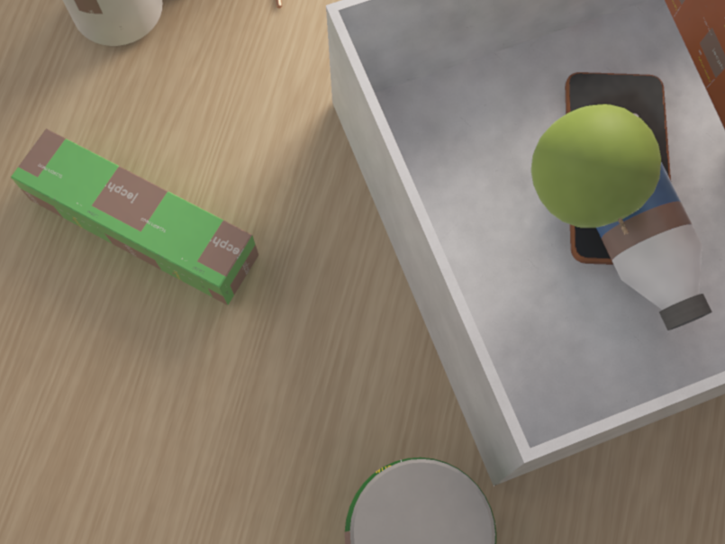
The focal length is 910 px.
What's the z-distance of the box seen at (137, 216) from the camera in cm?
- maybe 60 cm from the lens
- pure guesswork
60.6
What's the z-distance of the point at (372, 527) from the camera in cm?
48.8
